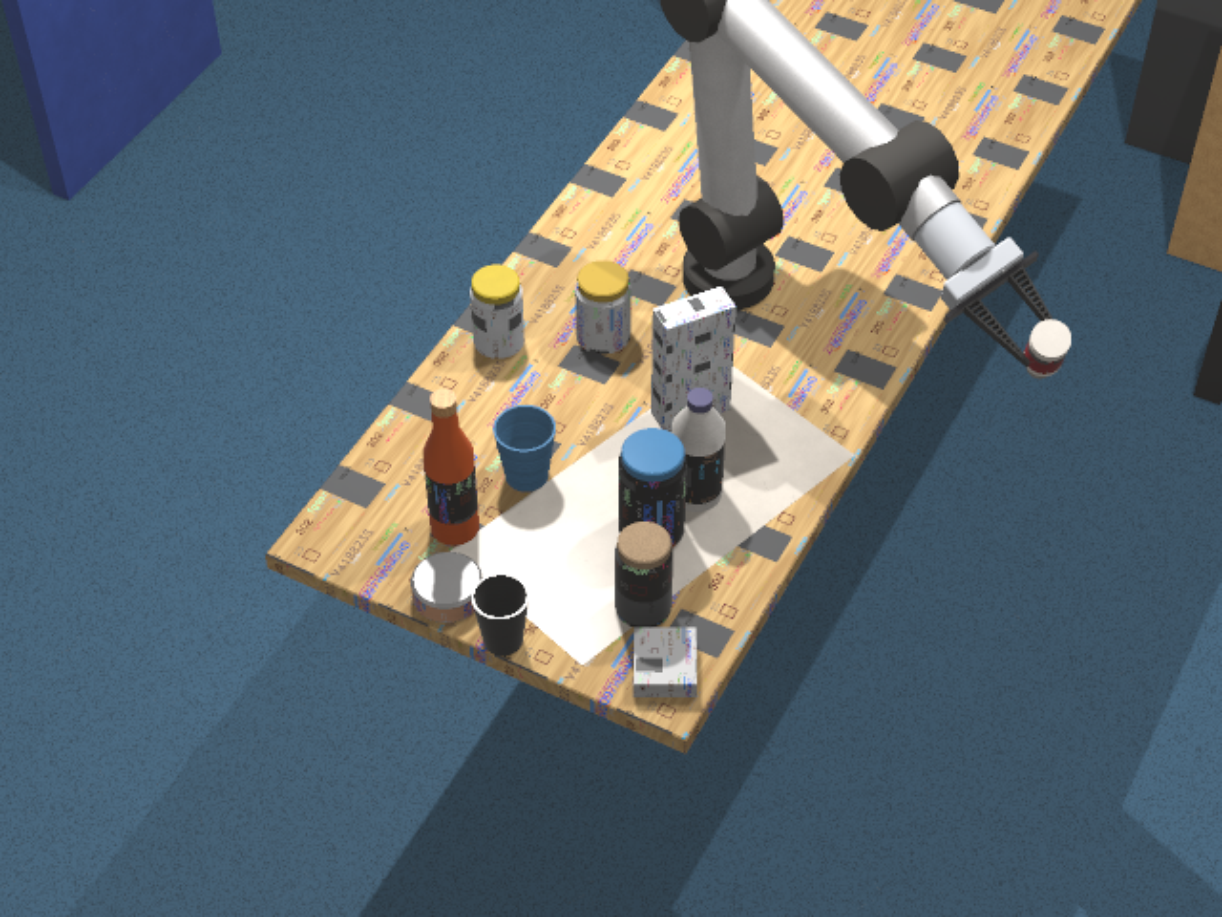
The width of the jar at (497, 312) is 0.06 m.
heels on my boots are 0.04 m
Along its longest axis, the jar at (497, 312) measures 0.12 m.
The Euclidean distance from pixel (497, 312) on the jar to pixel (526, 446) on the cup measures 0.19 m.
